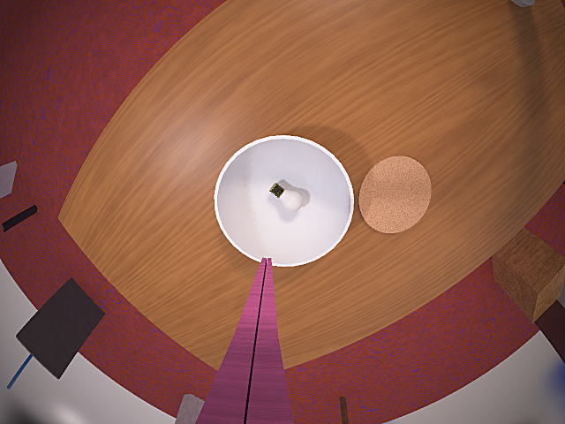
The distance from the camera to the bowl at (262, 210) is 268 millimetres.
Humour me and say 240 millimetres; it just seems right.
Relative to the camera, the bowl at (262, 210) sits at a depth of 268 millimetres.
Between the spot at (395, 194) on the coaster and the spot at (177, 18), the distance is 1380 millimetres.
